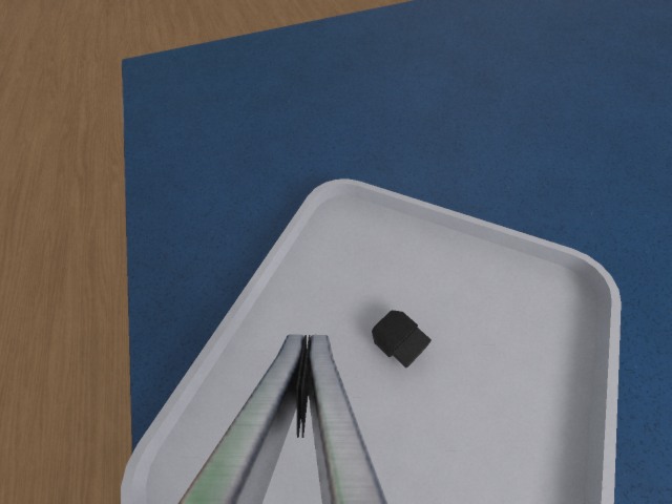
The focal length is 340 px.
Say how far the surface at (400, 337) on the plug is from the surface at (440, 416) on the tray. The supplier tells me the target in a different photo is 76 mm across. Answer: ~52 mm.
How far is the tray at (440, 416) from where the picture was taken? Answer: ~210 mm.
